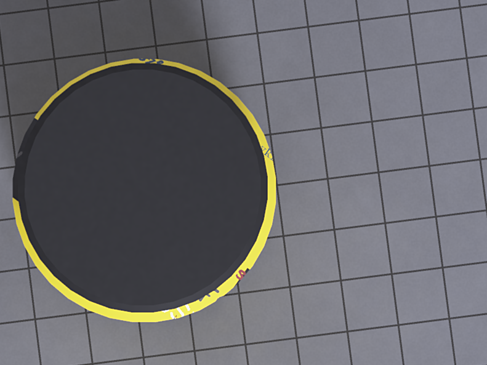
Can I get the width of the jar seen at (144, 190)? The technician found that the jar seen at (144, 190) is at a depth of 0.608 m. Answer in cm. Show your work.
Distance from the camera ≈ 60.8 cm (as stated)
Edge pixels: (13, 190), (275, 190)
Apparent span = 275 - 13 = 262 px
Focal length ≈ 2090 px
Real span = distance from the camera · apparent span / focal length = 60.8 · 262 / 2090 = 7.6 cm
